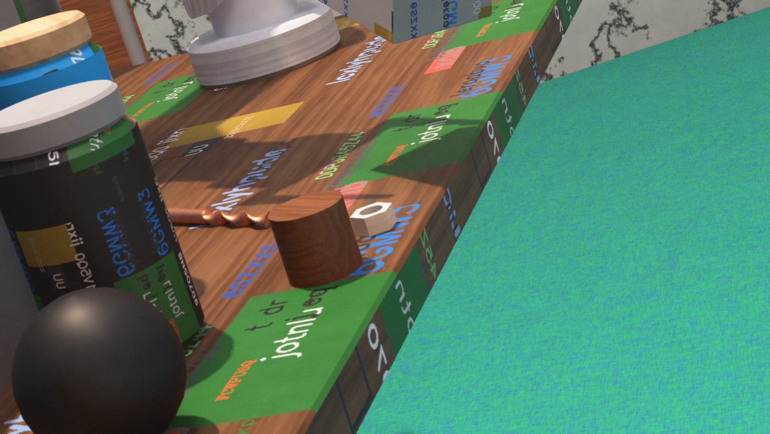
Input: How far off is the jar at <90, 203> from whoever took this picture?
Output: 67 cm
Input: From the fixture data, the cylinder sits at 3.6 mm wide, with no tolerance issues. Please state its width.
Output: About 3.6 cm, going by the photo. Is 3.6 mm a typo?
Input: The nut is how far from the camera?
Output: 78.4 cm
